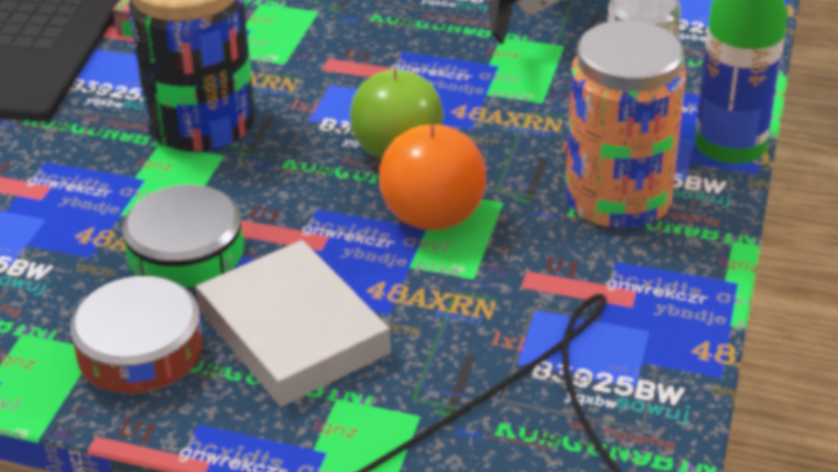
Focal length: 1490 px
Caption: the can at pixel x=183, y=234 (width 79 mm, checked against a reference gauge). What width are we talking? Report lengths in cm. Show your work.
Physical span ≈ 7.9 cm (given)
So the width is 7.9 cm.
